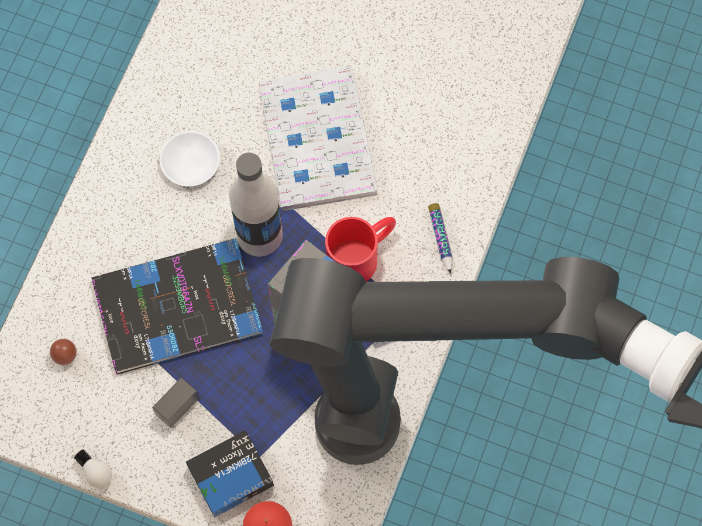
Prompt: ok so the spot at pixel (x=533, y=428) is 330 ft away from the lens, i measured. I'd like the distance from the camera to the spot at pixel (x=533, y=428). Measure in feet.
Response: It looks closer to 9.4 ft, so I'd double-check that 330 ft.

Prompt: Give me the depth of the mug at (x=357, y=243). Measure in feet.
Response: Somewhere near 7.2 ft.

